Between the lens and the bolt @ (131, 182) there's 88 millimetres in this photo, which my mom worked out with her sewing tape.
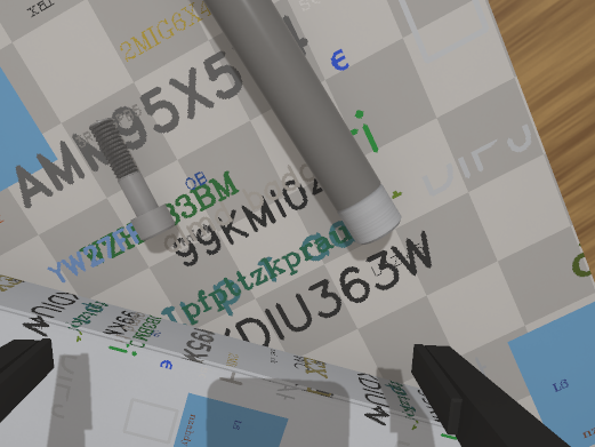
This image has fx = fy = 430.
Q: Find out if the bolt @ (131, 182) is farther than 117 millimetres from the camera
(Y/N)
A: N
